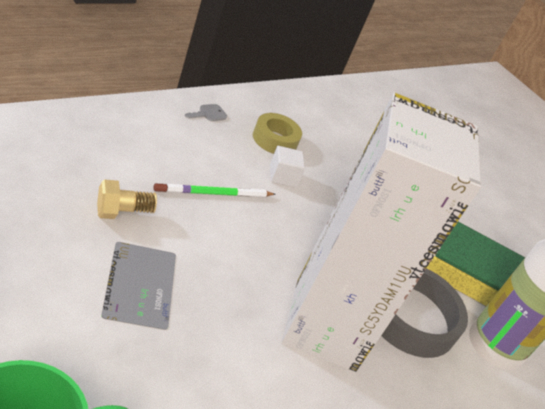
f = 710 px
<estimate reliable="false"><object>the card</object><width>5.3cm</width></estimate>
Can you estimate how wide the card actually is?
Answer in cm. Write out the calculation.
Distance from the camera ≈ 59.6 cm
Opposite edges: (108, 279), (171, 292)
Apparent size = √((171 - 108)² + (292 - 279)²) = 64 px
Real size = distance from the camera × apparent size / focal length = 59.6 × 64 / 710 = 5.4 cm
